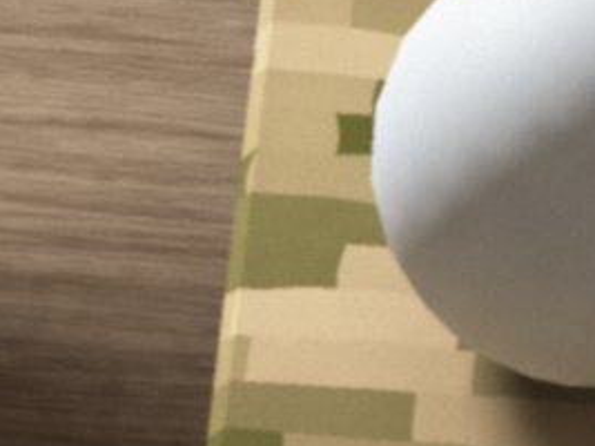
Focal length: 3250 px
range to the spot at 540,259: 38.1 centimeters
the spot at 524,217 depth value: 37.9 centimeters
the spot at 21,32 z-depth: 148.4 centimeters
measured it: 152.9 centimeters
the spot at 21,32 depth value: 152.9 centimeters
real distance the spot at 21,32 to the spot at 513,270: 114.9 centimeters
